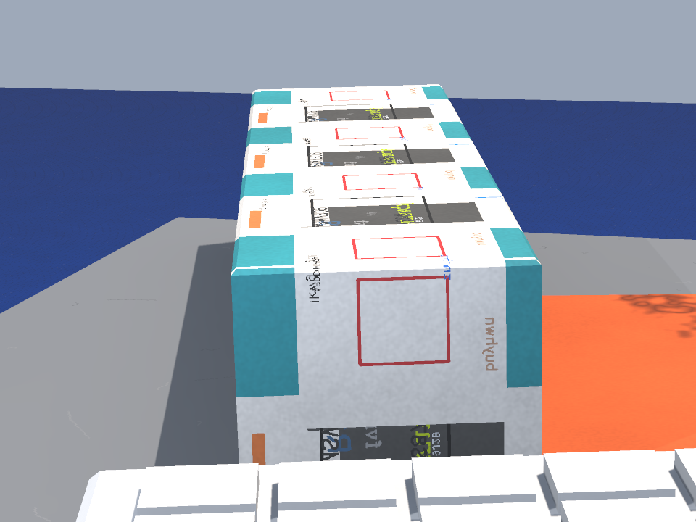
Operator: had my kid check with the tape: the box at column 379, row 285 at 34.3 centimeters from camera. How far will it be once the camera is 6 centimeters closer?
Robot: 28.3 centimeters
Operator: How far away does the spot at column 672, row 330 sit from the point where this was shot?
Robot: 45.8 centimeters
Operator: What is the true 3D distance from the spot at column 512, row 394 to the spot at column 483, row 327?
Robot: 1.4 centimeters
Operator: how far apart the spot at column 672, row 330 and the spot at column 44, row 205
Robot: 390.8 centimeters
